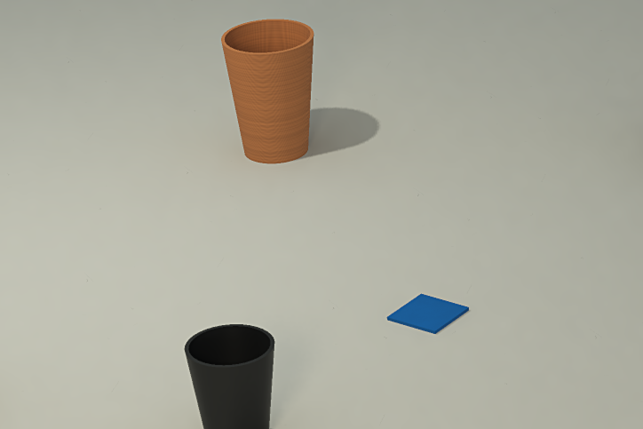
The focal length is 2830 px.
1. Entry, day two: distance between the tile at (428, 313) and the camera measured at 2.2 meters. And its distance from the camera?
2.2 meters
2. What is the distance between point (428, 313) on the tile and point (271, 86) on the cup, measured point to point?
0.33 meters
